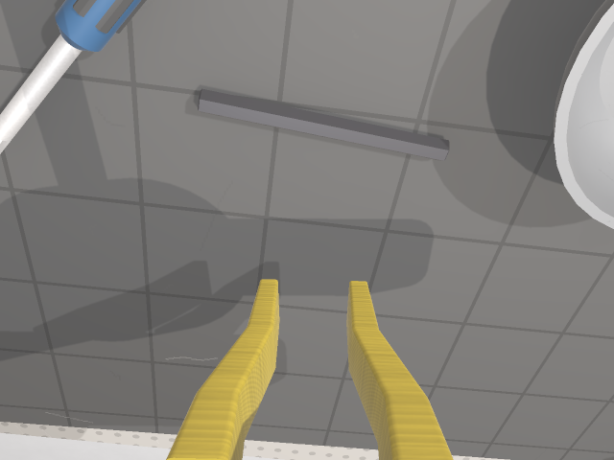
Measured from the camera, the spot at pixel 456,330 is 219 mm away.
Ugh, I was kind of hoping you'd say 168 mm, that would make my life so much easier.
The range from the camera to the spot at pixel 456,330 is 219 mm.
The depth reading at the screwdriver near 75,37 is 132 mm.
